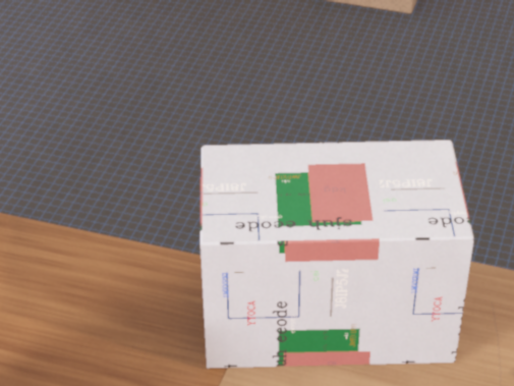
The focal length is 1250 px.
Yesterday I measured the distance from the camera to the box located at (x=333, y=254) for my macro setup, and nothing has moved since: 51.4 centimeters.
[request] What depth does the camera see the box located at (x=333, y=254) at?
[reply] 51.4 centimeters
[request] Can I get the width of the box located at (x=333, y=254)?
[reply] 11.1 centimeters
